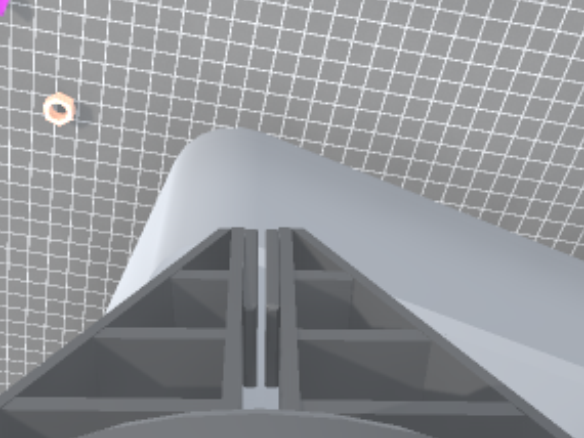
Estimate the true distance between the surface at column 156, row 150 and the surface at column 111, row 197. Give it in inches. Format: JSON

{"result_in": 1.1}

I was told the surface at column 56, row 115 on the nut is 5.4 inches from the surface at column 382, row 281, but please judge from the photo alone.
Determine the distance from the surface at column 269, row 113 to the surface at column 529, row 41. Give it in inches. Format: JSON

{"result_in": 3.5}

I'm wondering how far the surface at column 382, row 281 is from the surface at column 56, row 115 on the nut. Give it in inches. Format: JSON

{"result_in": 5}

